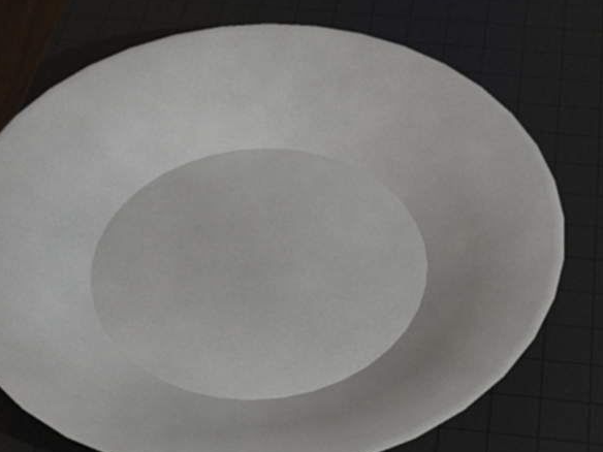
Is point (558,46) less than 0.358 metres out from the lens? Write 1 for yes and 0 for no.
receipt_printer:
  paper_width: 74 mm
0
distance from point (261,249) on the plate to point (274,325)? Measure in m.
0.03 metres
